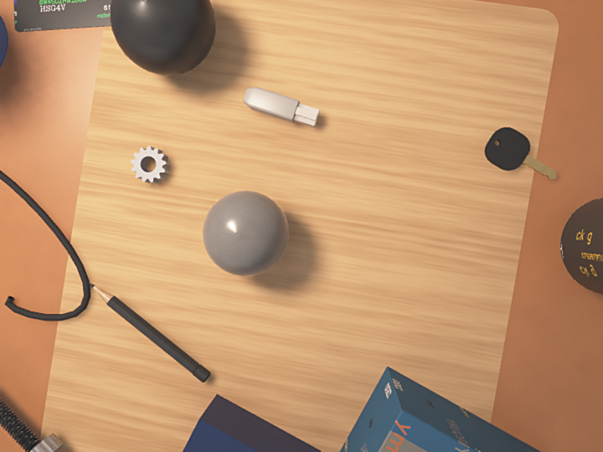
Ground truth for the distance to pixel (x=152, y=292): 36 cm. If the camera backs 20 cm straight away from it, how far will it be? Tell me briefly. That would be 56 cm.
